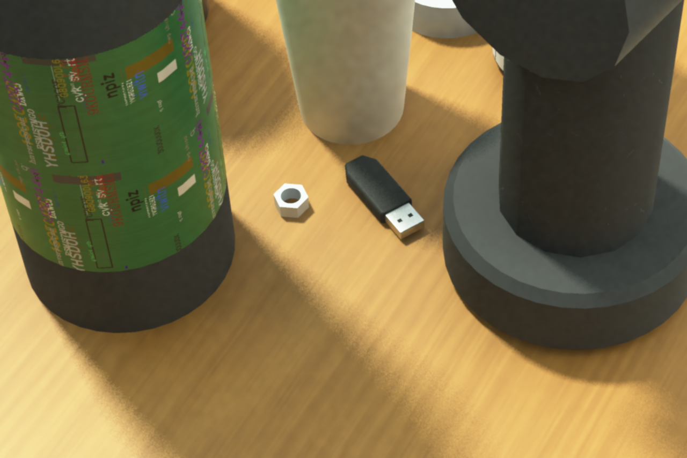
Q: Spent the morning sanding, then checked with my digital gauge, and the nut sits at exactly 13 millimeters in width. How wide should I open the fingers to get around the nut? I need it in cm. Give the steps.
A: Actual size = 1.3 cm (from the question)
So the width is 1.3 cm.
